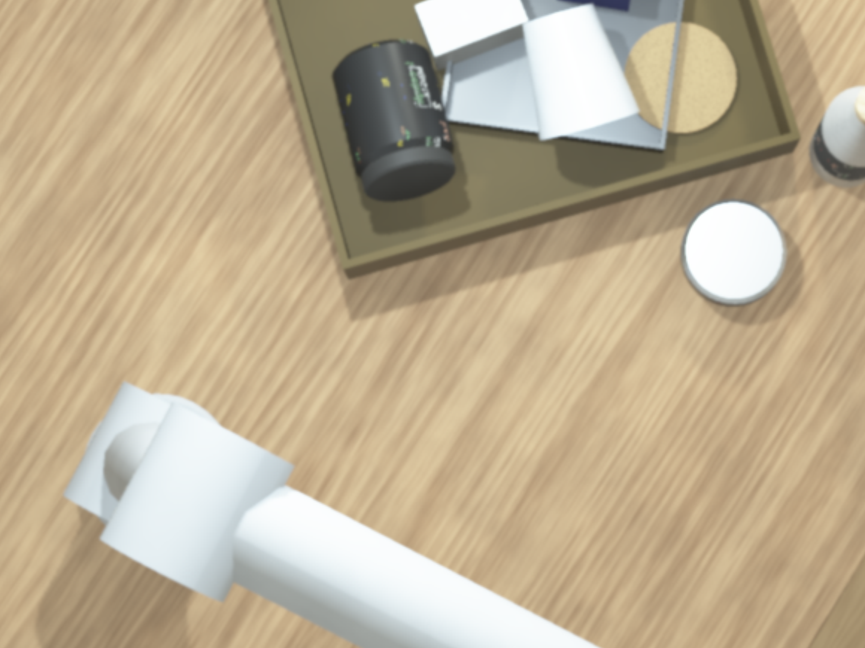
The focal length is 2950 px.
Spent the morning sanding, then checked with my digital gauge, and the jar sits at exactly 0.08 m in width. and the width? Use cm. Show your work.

Real size = 8.0 cm, as given
No estimate is needed, so the answer is 8.0 cm.
